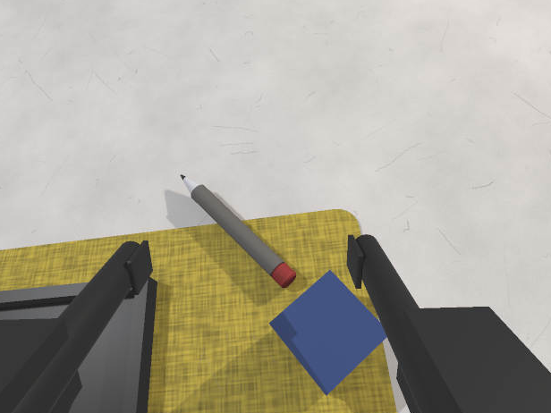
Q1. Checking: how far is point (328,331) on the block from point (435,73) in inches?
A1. 7.9 in

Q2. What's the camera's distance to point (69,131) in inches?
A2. 10.7 in

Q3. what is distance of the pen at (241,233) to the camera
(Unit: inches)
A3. 8.1 in

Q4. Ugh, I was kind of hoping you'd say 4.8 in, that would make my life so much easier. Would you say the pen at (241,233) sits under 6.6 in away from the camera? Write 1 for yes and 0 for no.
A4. 0

